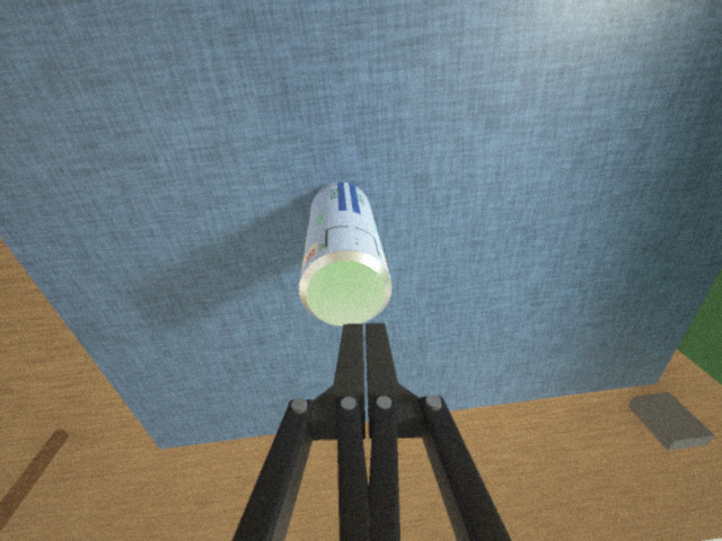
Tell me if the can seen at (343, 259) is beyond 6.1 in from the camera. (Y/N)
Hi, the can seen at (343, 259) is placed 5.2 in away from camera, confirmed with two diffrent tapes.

N

